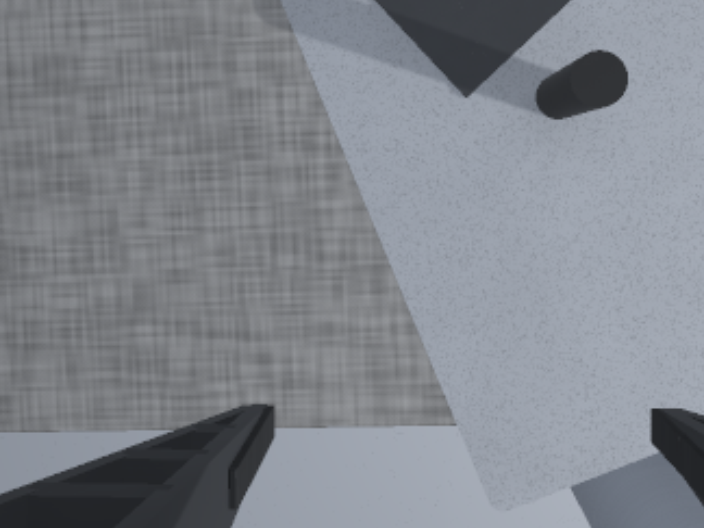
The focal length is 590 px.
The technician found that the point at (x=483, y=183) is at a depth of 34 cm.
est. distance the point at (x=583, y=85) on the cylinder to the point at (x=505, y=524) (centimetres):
104.2
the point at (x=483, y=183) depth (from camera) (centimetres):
34
